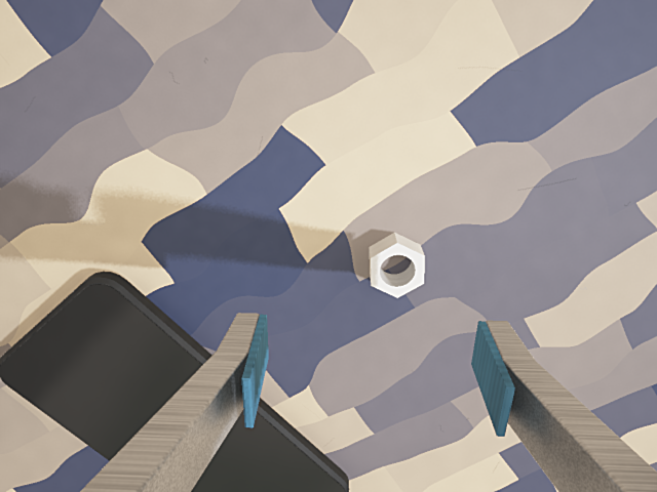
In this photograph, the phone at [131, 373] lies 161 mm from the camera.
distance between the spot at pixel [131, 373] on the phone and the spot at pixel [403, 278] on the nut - 90 mm
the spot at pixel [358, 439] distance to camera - 179 mm
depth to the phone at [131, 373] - 161 mm
